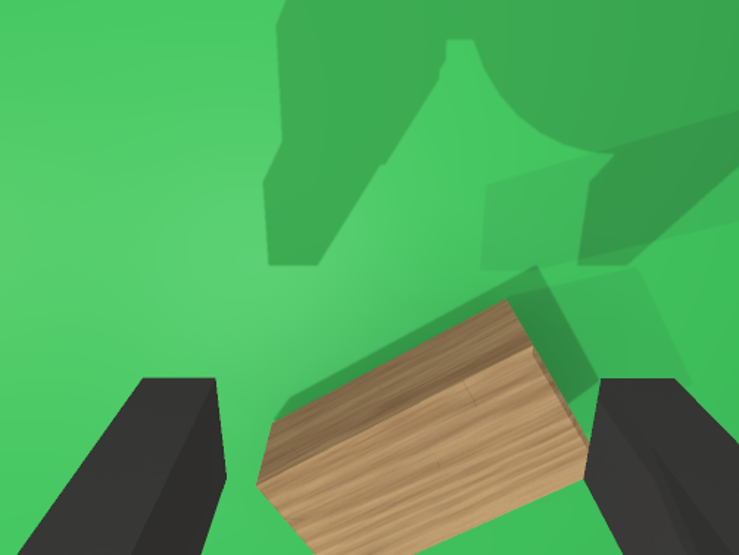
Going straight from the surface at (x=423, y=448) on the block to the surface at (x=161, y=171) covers 101 millimetres.
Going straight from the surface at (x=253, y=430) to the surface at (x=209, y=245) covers 64 millimetres.
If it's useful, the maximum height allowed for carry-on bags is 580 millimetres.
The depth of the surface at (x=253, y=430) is 175 millimetres.
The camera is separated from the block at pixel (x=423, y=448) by 141 millimetres.
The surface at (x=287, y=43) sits 131 millimetres from the camera.
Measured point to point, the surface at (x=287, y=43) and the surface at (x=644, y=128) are 94 millimetres apart.
